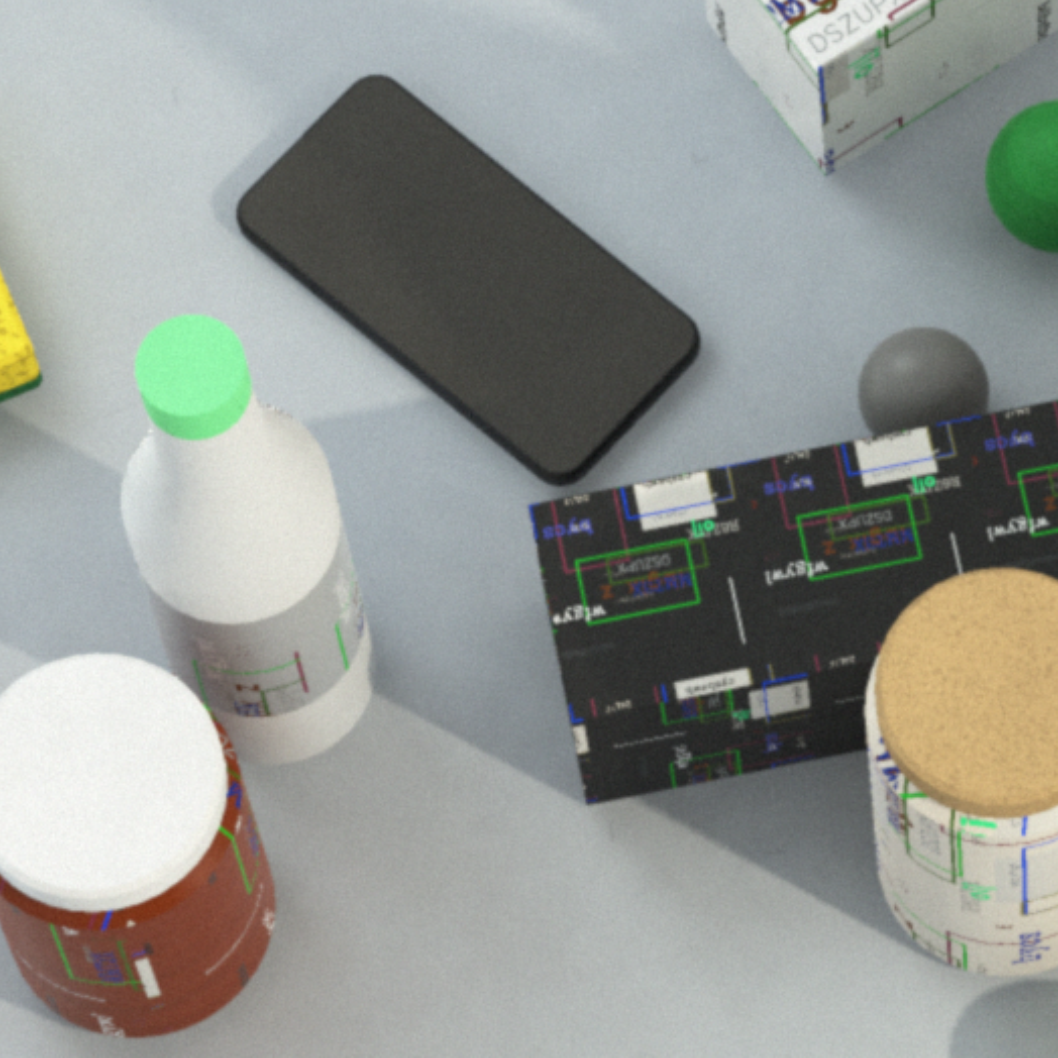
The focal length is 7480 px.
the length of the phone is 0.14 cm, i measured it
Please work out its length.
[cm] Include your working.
0.14 cm can't be right, so I'll go by the picture.
Distance from the camera ≈ 228.2 cm
Endpoints: (298, 140), (639, 418)
Span in the image = √((639 − 298)² + (418 − 140)²) = 440 px
Real span = distance from the camera × span in the image ÷ focal length = 228.2 × 440 ÷ 7480 = 13.4 cm
